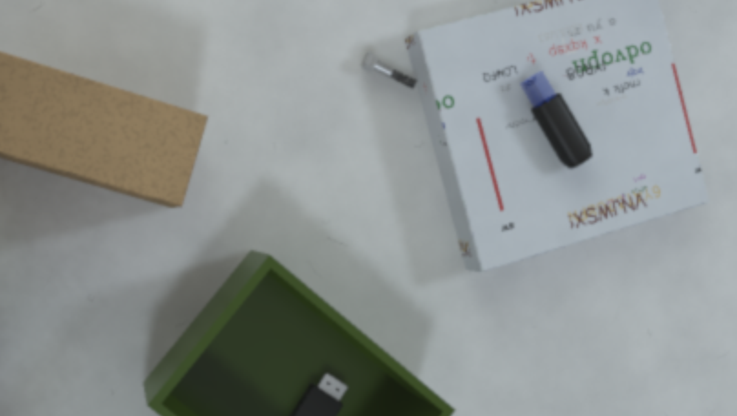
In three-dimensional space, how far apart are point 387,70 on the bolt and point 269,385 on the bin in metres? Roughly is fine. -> roughly 0.18 m
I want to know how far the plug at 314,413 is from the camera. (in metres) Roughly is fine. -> It's roughly 0.47 m from the lens.
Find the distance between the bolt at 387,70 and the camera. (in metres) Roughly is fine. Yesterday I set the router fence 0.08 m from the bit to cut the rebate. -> Depth: 0.49 m.
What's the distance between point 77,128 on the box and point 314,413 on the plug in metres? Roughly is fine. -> My estimate is 0.2 m.
